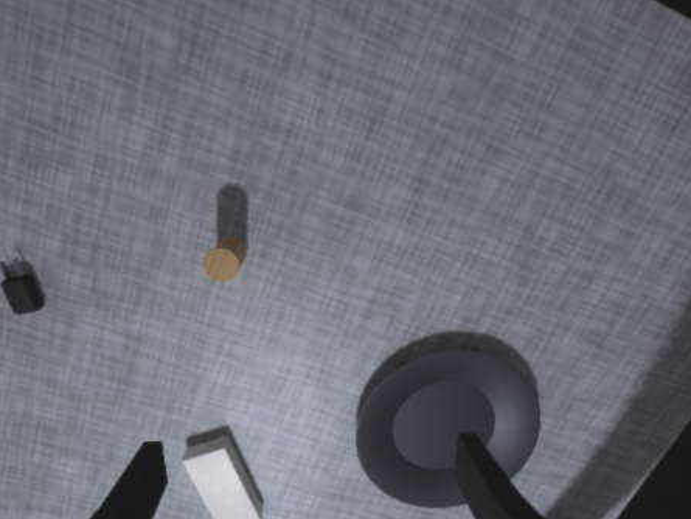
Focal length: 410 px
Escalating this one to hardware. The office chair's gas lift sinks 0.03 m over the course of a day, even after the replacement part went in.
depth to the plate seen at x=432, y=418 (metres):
0.425
